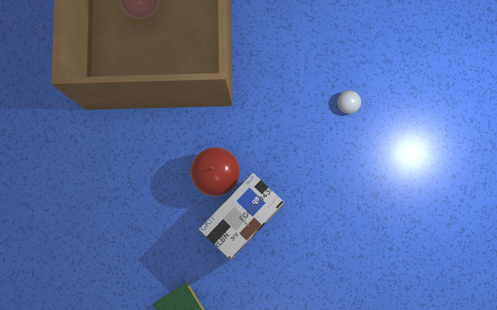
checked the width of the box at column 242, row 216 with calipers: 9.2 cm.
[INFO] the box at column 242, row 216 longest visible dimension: 16.1 cm
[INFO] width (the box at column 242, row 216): 9.2 cm
